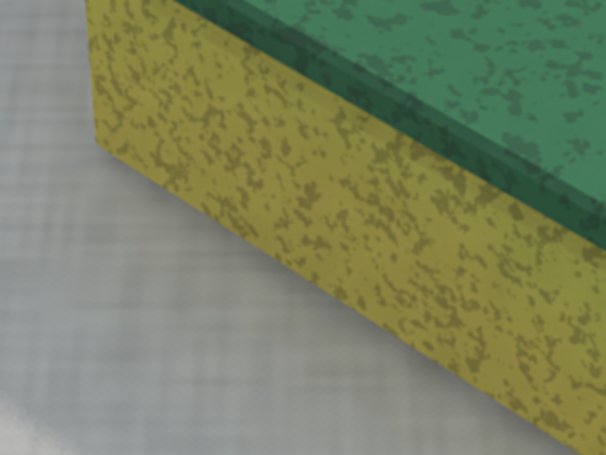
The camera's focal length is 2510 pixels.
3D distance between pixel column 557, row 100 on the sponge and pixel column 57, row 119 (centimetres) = 8.4
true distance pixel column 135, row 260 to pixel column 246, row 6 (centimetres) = 4
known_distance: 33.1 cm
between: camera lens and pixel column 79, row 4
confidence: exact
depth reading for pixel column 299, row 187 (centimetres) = 27.9
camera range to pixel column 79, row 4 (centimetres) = 33.1
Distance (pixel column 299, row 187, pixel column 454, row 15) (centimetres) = 2.7
